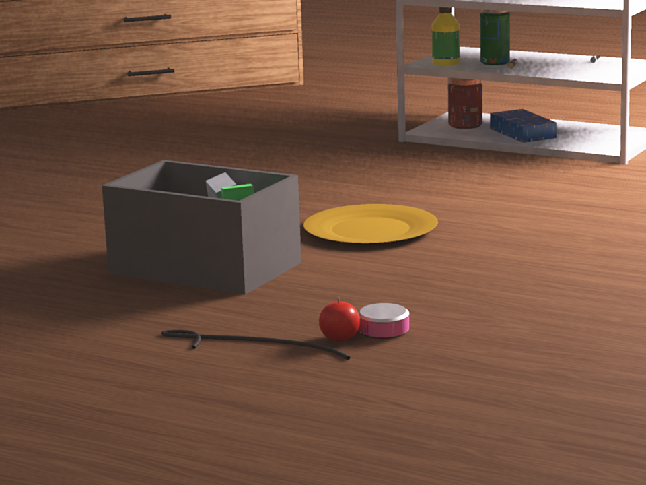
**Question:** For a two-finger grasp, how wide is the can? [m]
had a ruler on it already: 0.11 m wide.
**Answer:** 0.11

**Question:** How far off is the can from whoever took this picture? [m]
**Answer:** 3.71

